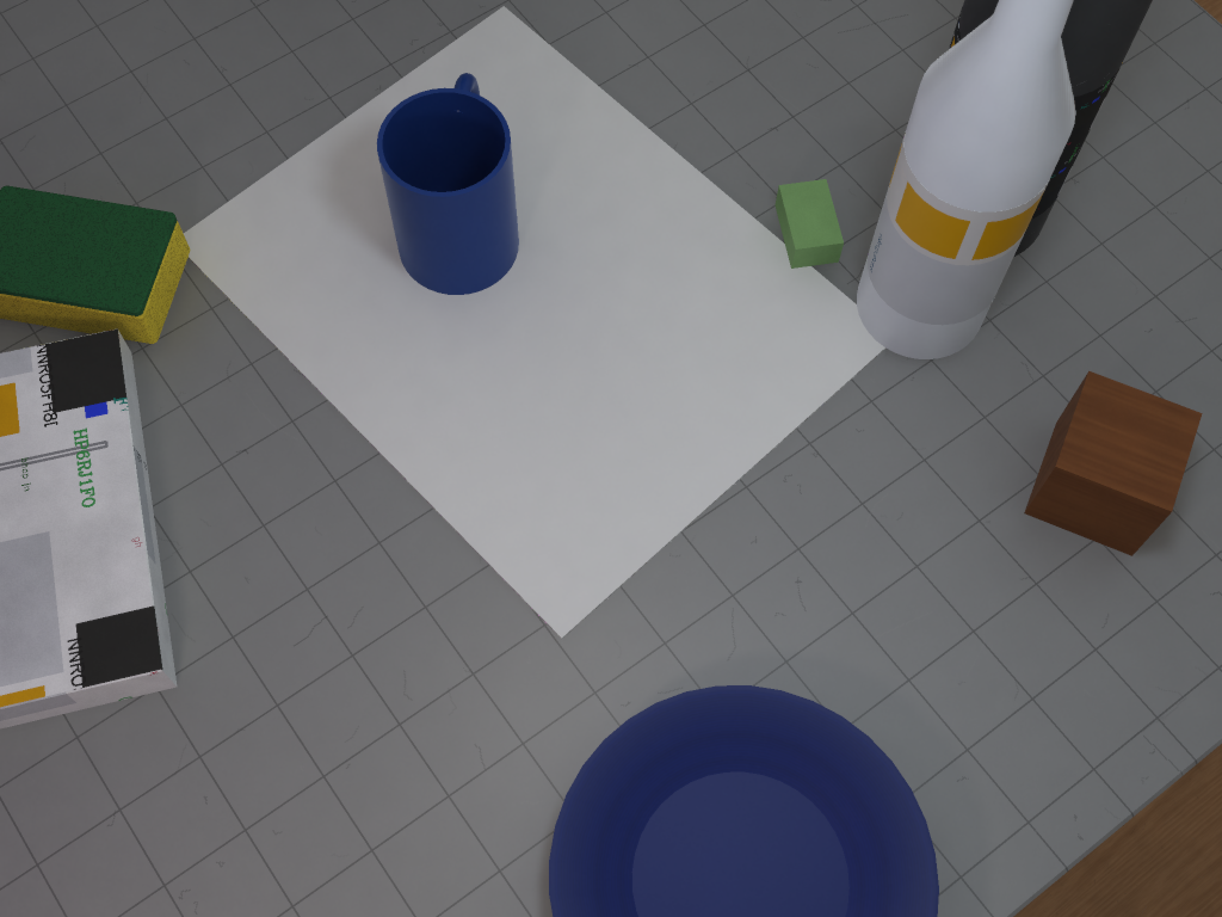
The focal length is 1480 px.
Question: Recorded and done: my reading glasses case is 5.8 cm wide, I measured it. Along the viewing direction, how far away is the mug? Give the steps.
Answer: Actual size ≈ 7.0 cm
Opposite edges: (388, 200), (512, 173)
Size in the image = sqrt((512 - 388)^2 + (200 - 173)^2) = 127 px
Distance = focal length * actual size / size in the image = 1480 * 7.0 / 127 = 81.6 cm
